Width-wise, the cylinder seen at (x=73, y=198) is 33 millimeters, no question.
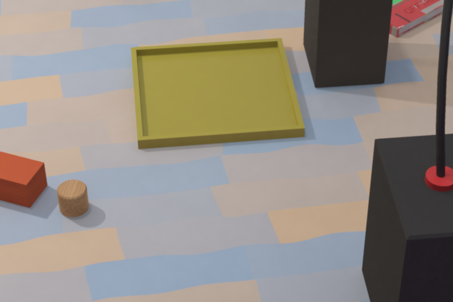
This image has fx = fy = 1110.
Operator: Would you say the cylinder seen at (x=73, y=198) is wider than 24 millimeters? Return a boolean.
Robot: True
